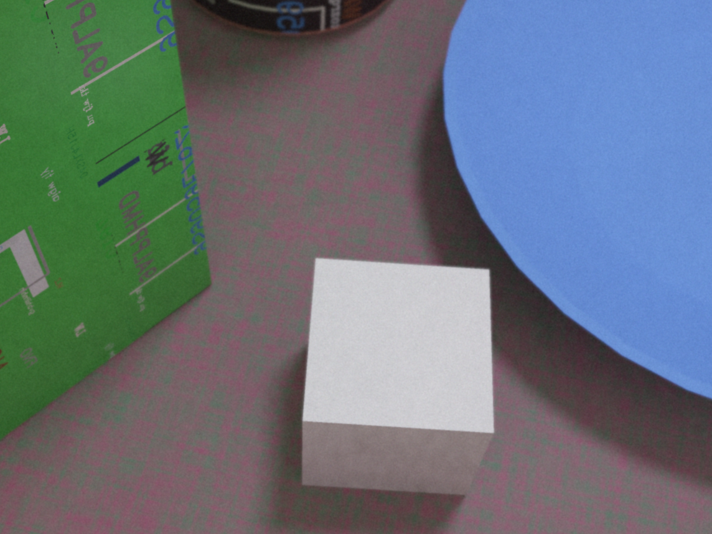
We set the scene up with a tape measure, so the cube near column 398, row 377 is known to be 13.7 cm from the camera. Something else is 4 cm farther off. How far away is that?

17.7 cm

